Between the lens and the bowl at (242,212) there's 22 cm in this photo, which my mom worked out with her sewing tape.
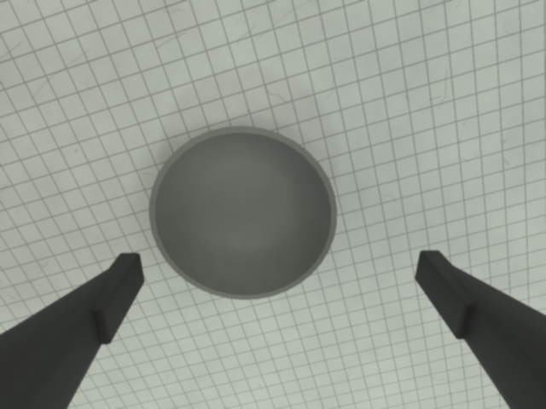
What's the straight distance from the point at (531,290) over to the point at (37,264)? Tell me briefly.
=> 36 cm
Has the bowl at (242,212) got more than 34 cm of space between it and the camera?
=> nope
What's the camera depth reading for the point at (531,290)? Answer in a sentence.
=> The camera is 25 cm from the point at (531,290).
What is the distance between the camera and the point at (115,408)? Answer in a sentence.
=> The camera is 28.5 cm from the point at (115,408).
